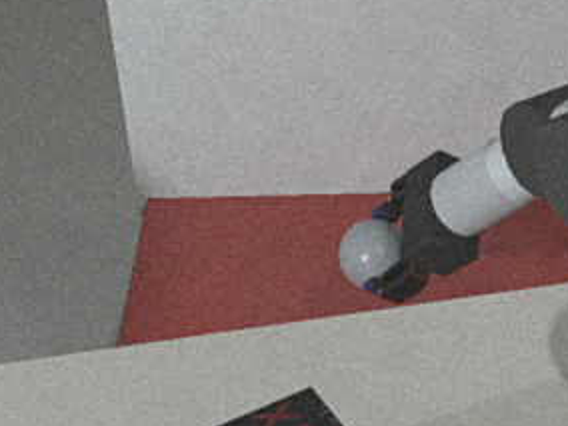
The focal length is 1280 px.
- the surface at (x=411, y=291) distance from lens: 43.8 inches
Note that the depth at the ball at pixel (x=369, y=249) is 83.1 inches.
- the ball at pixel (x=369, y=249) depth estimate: 83.1 inches
